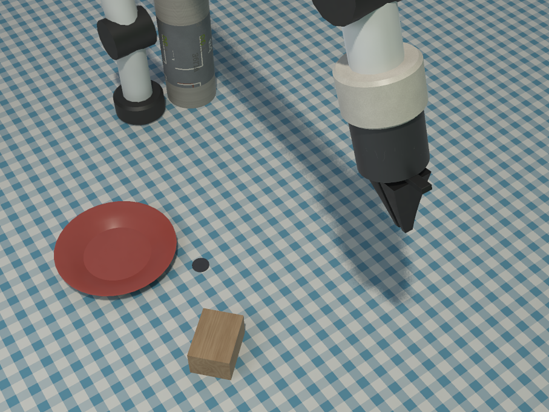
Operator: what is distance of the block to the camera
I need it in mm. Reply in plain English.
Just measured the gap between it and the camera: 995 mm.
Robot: The camera is 995 mm from the block.
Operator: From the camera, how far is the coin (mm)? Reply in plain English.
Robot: It's 1132 mm away.
